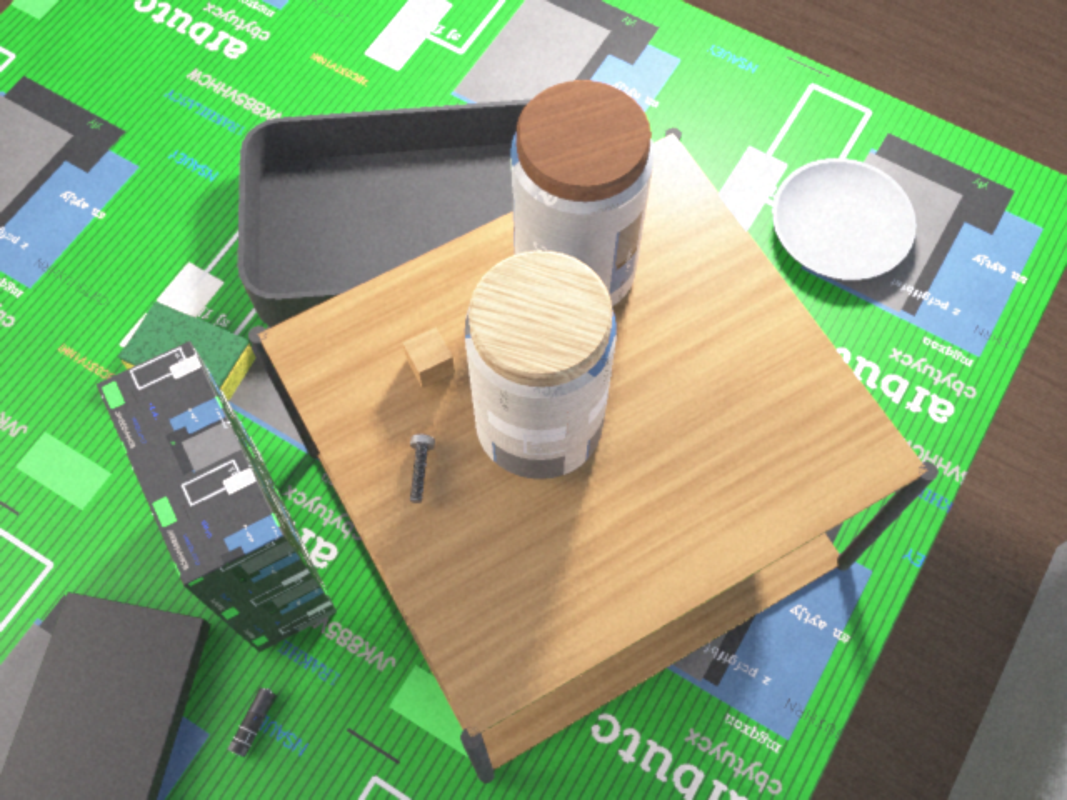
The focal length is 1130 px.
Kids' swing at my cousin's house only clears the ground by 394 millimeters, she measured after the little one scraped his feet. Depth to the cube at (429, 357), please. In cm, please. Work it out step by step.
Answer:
Actual size ~ 2.5 cm
Edge pixels: (412, 366), (447, 348)
Size in pixels = sqrt((447 - 412)**2 + (366 - 348)**2) = 39 px
Depth = focal length * actual size / size in pixels = 1130 * 2.5 / 39 = 72.4 cm
